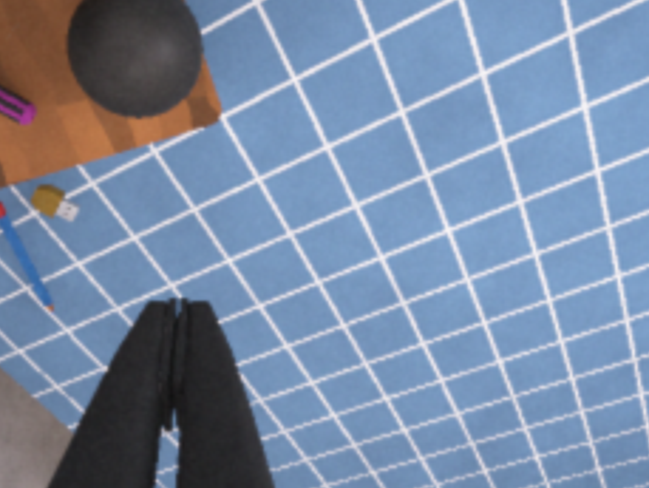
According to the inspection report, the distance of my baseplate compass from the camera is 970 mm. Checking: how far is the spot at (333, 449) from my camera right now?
~519 mm
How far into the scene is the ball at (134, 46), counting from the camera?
~226 mm
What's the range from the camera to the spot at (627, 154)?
~374 mm
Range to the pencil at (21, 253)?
~343 mm
